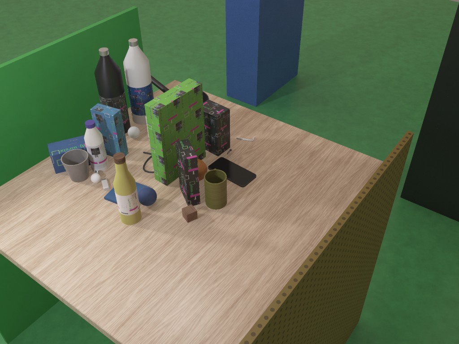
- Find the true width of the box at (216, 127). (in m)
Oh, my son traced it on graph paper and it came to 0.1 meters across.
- In reality, the box at (216, 127) is 0.1 meters wide.
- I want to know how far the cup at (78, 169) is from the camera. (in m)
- The camera is separated from the cup at (78, 169) by 1.77 meters.
